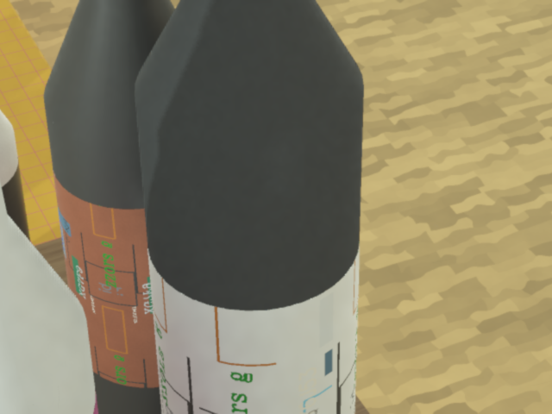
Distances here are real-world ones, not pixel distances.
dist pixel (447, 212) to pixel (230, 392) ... 122.7 cm
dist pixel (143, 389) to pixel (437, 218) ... 113 cm
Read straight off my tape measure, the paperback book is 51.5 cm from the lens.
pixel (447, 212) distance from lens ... 184.1 cm
